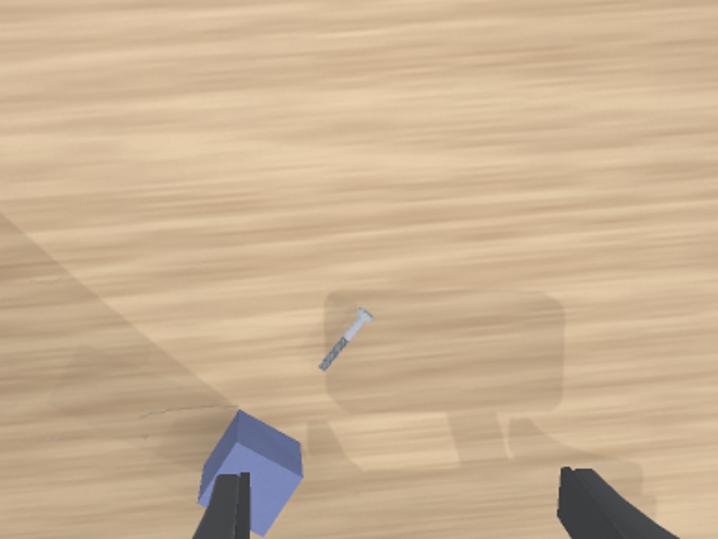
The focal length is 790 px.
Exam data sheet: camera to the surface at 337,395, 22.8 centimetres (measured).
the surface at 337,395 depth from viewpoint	22.8 centimetres
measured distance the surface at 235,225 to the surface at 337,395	5.8 centimetres
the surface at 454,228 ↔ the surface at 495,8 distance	5.9 centimetres
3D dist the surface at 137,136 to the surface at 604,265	13.3 centimetres
